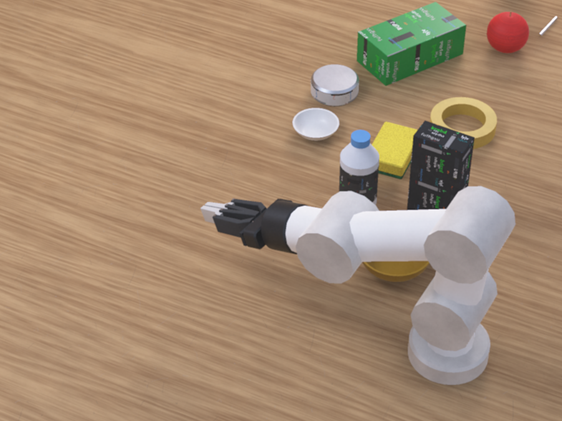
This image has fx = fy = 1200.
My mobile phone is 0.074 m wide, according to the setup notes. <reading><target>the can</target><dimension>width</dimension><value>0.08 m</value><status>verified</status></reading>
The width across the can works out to 0.08 m.
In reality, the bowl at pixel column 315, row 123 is 0.08 m wide.
